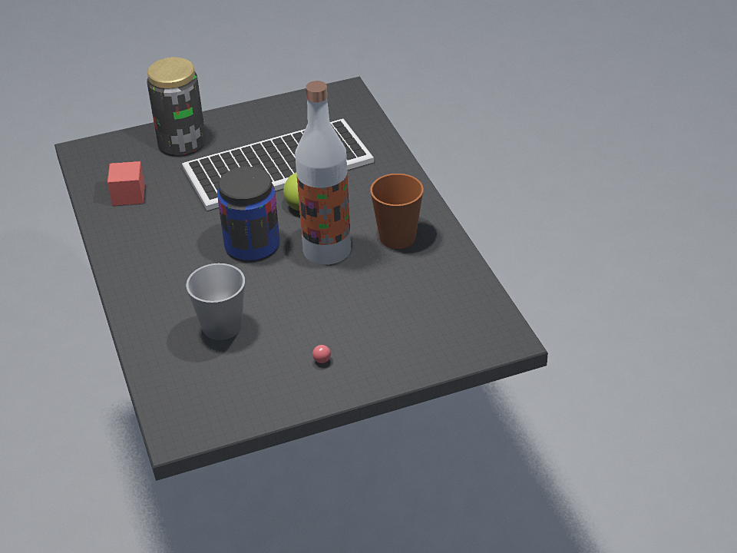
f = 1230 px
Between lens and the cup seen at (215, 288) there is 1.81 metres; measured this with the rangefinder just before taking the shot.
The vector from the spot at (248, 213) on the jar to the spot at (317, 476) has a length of 0.92 metres.
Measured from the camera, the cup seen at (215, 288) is 1.81 metres away.
